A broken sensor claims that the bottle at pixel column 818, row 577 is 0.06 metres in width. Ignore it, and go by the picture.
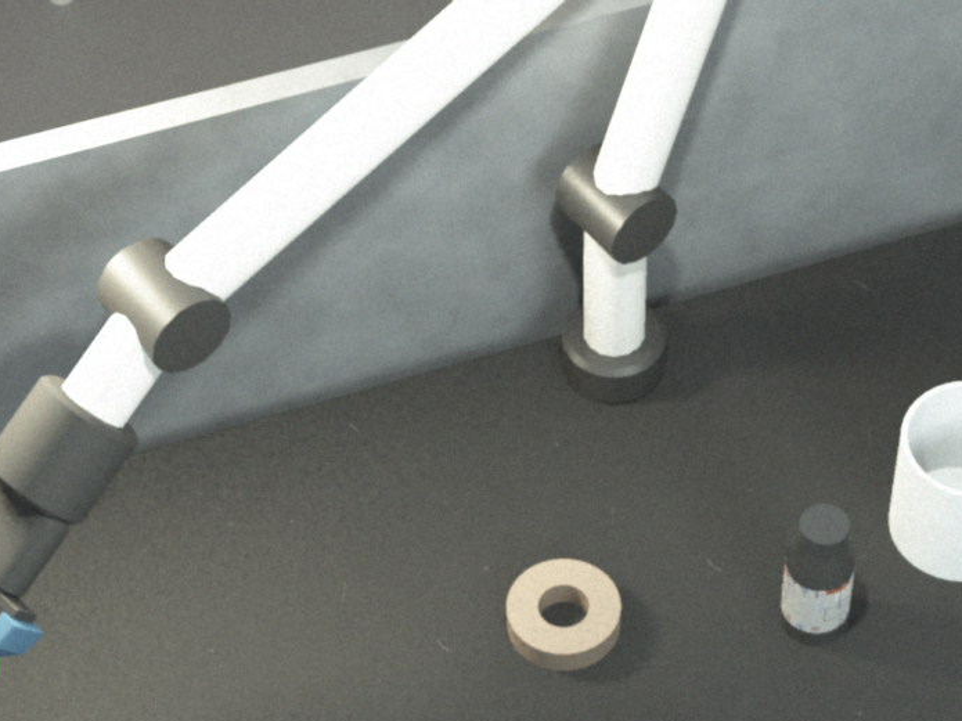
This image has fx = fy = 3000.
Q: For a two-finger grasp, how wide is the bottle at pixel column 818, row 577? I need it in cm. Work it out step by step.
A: Distance from the camera ≈ 181.3 cm
Opposite edges: (785, 570), (851, 579)
Apparent size = √((851 - 785)² + (579 - 570)²) = 67 px
Real size = distance from the camera · apparent size / focal length = 181.3 · 67 / 3000 = 4.0 cm
